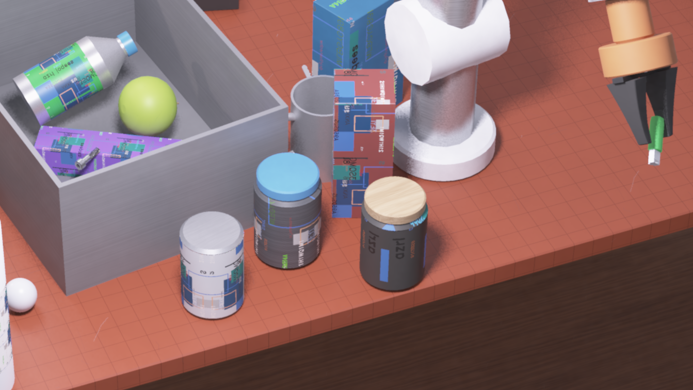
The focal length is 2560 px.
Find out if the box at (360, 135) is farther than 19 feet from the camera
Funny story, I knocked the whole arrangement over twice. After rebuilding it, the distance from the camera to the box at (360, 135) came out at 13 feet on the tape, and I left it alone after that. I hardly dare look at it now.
Nope

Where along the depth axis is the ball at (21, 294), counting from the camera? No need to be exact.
About 13 feet

